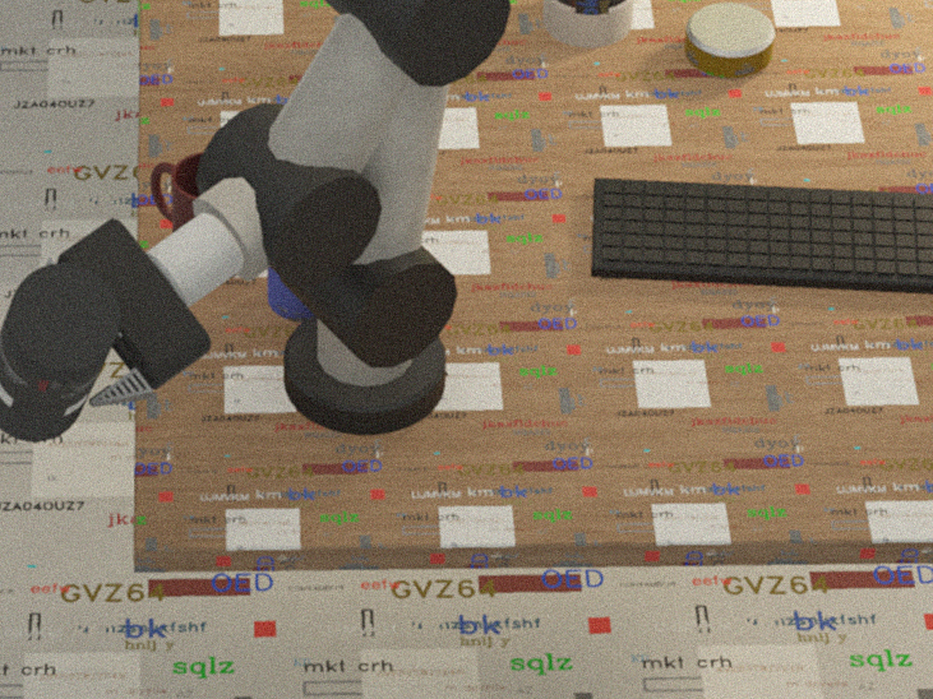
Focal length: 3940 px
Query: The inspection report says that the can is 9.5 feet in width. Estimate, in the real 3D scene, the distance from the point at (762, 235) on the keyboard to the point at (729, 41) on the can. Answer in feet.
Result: 0.9 feet or so.
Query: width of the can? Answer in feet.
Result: I think there's been a mix-up: it looks like 0.3 feet, not 9.5 feet.
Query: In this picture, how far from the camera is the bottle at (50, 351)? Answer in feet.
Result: Estimated at 10.2 feet.
